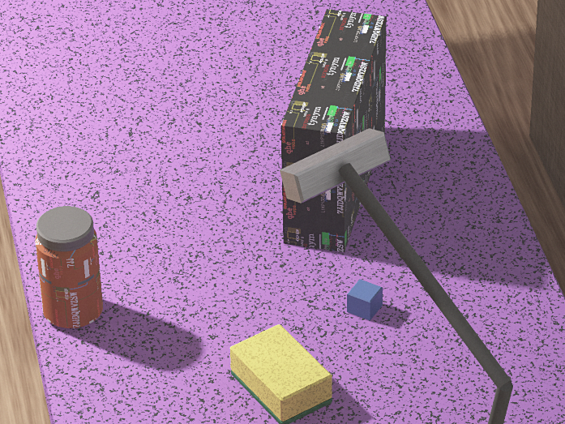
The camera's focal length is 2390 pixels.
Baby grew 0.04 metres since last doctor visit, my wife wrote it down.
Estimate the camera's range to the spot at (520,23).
3.85 metres, roughly.

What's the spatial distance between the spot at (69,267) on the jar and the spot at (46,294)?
About 0.05 metres, straight-line.

